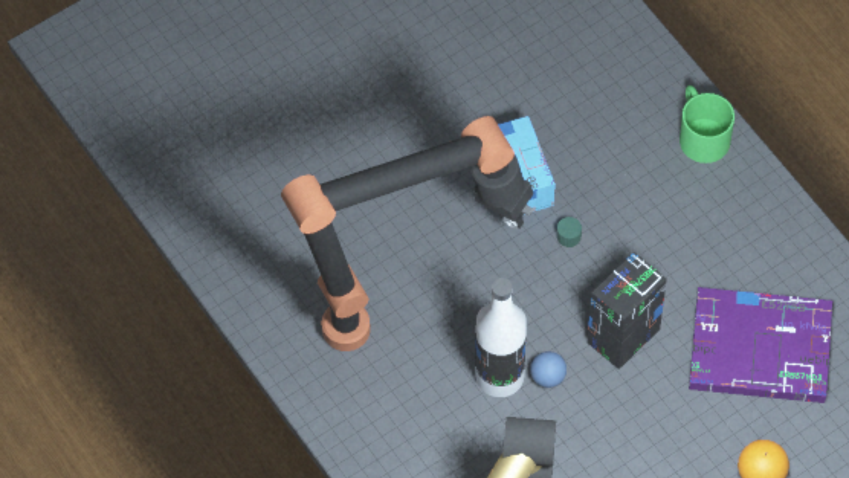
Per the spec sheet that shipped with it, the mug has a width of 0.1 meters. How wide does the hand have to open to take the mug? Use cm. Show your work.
Real size ≈ 10.0 cm (your figure)
No estimate is needed, so the answer is 10.0 cm.
